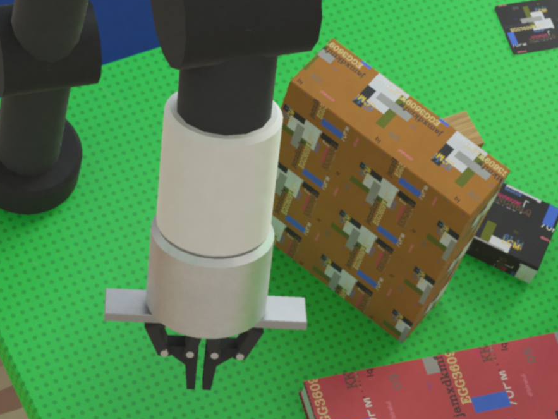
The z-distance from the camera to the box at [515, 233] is 1688 millimeters.
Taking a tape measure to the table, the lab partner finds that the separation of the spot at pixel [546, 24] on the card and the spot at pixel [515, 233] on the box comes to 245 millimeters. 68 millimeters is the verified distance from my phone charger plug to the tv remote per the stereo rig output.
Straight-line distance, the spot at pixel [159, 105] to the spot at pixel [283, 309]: 570 millimeters.
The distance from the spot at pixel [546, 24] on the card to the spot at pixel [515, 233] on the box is 245 millimeters.
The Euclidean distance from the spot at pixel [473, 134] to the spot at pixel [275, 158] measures 650 millimeters.
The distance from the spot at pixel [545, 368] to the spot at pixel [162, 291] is 578 millimeters.
